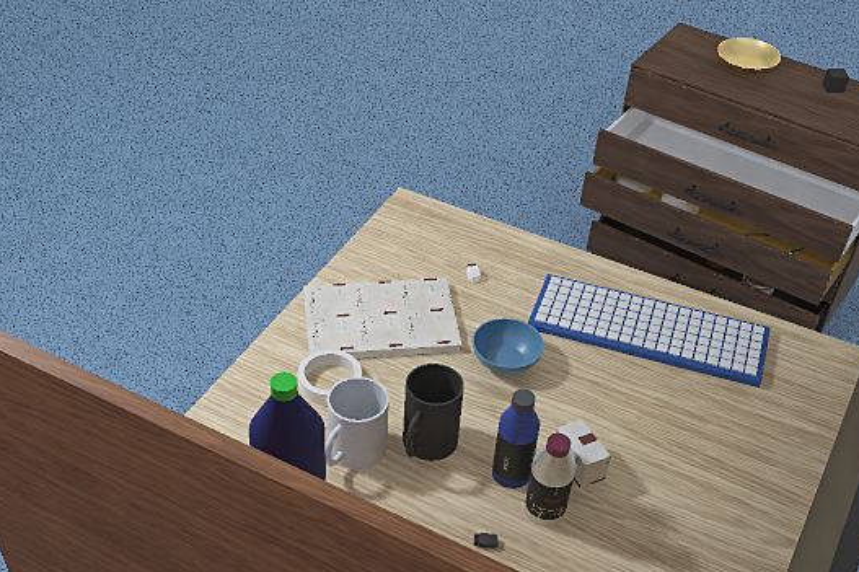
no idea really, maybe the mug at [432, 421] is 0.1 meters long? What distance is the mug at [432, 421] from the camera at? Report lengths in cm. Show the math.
Actual span ≈ 13.4 cm
Edge pixels: (426, 460), (437, 364)
Apparent span = √((437 − 426)² + (460 − 364)²) = 97 px
Focal length ≈ 1080 px
Distance = focal length × actual span ÷ apparent span = 1080 × 13.4 ÷ 97 = 149.2 cm
